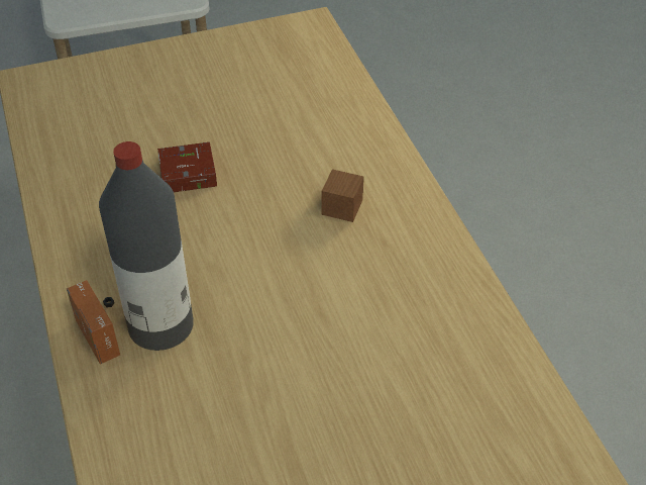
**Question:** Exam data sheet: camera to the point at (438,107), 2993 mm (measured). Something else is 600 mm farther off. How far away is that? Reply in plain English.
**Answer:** That comes to 3593 mm.

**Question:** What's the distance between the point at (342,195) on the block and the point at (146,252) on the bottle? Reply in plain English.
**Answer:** The segment joining the point at (342,195) on the block and the point at (146,252) on the bottle has a length of 365 mm.

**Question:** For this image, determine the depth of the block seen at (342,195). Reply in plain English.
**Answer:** Relative to the camera, the block seen at (342,195) sits at a depth of 1384 mm.

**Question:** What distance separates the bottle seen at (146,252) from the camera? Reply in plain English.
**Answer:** The range from the camera to the bottle seen at (146,252) is 1116 mm.

